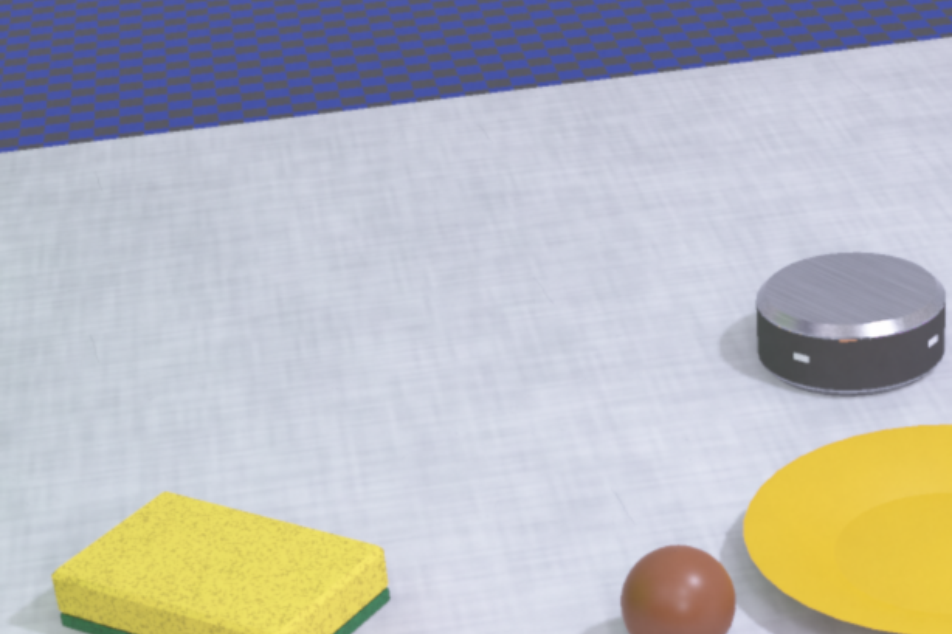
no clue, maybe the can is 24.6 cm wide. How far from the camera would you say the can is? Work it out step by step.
Real size ≈ 8.3 cm
Endpoints: (757, 324), (945, 324)
Apparent size = 945 - 757 = 188 px
Focal length ≈ 2330 px
Distance from the camera = focal length * real size / apparent size = 2330 * 8.3 / 188 = 102.9 cm
